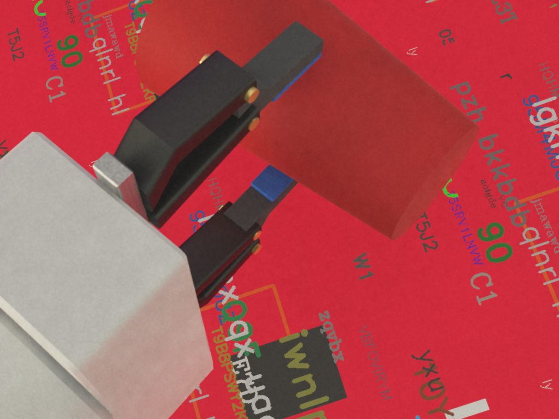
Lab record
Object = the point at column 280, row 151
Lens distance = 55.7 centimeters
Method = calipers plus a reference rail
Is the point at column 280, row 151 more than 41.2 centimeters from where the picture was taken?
yes
